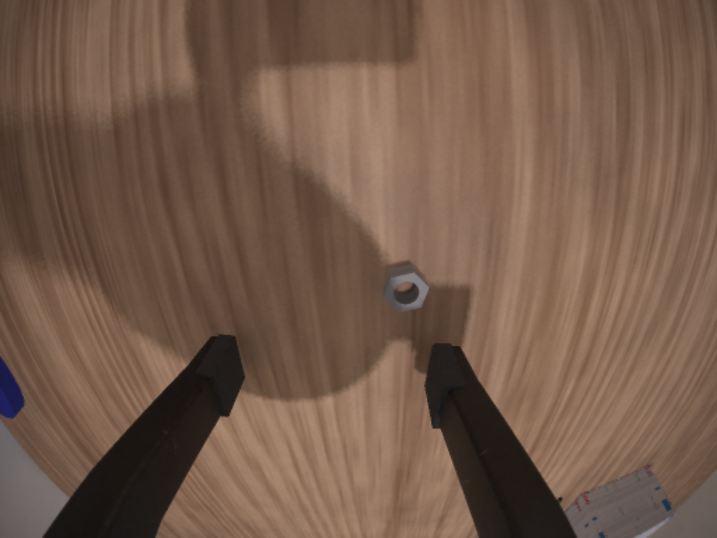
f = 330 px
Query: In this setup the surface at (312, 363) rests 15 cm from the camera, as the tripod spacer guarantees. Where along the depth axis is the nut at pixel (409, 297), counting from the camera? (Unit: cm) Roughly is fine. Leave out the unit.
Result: 13
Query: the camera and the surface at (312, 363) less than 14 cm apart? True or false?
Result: false
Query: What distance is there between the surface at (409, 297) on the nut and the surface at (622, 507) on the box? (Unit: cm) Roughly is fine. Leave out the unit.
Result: 35
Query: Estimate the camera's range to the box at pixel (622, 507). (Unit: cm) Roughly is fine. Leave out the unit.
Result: 19
